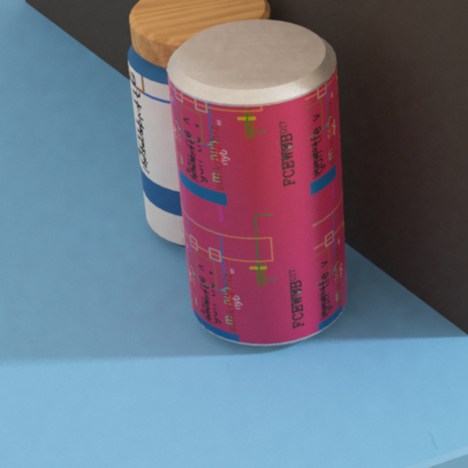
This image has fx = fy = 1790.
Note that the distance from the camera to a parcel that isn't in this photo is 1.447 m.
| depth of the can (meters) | 0.691 |
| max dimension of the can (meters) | 0.134 |
